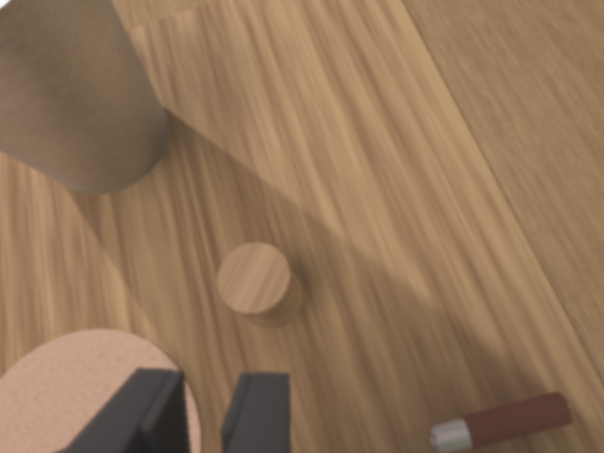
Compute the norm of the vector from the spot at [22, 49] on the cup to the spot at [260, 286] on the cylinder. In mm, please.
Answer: 95 mm
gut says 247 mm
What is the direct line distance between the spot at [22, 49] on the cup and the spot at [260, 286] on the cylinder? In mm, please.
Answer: 95 mm
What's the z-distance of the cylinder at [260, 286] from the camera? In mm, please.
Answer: 162 mm
